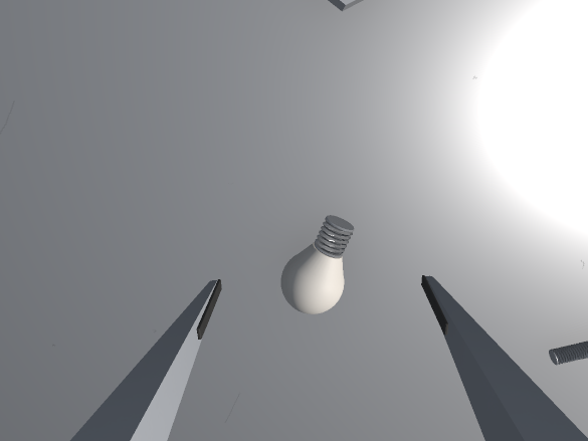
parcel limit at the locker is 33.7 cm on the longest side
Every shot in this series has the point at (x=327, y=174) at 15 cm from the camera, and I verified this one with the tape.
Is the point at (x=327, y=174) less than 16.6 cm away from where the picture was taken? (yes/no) yes
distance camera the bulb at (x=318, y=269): 14.2 cm from the camera.
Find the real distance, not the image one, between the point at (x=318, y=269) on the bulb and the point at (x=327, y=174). It comes to 3.5 cm.
